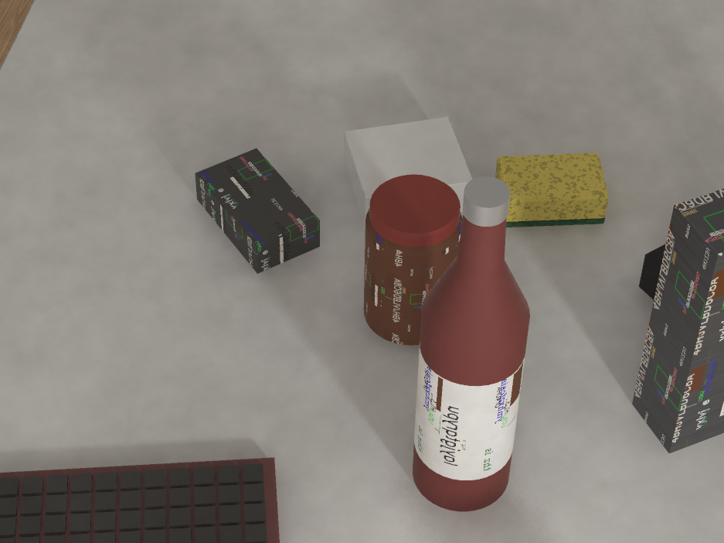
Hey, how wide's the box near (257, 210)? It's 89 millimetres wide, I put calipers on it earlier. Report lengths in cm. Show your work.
Physical span: about 8.9 cm, as given
So the width is 8.9 cm.
